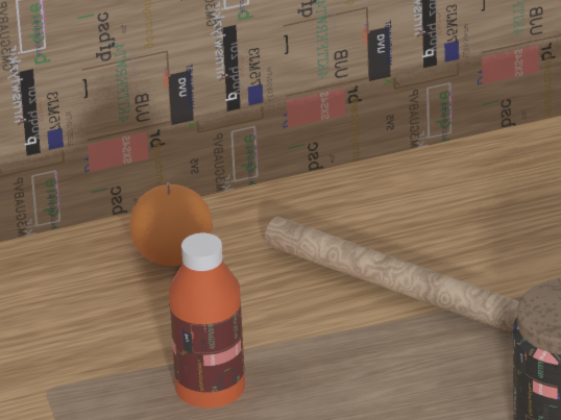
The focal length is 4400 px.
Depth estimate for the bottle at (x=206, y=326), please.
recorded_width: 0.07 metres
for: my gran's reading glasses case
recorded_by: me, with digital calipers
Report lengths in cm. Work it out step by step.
Real span ~ 5.2 cm
Endpoints: (171, 322), (241, 318)
Span in pixels = sqrt((241 - 171)**2 + (322 - 318)**2) = 70 px
Depth = focal length * real span / span in pixels = 4400 * 5.2 / 70 = 326.9 cm
